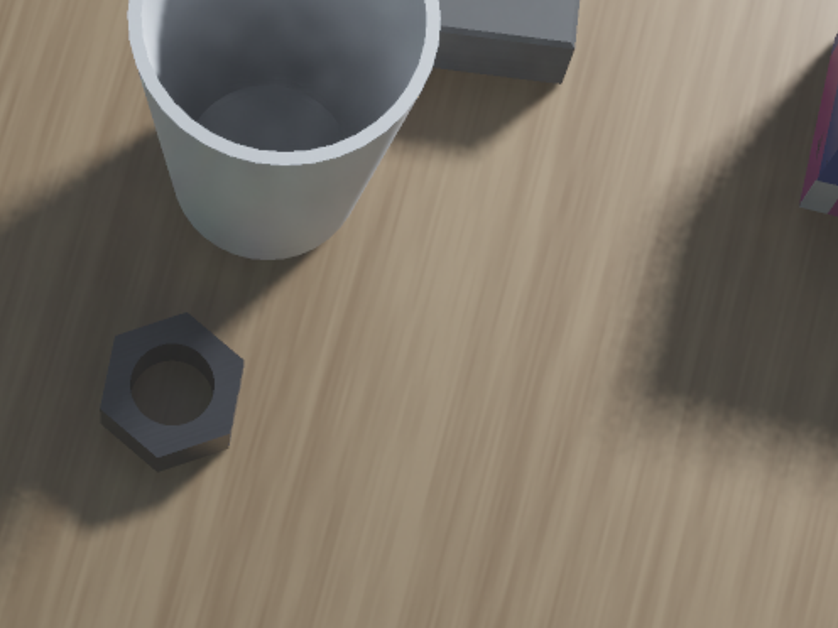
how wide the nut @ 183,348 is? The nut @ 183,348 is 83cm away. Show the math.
Distance ≈ 83.0 cm (from the question)
Edges: (107, 379), (235, 405)
Size in the image = sqrt((235 - 107)^2 + (405 - 379)^2) = 131 px
Focal length ≈ 3170 px
Physical size = distance * size in the image / focal length = 83.0 * 131 / 3170 = 3.4 cm
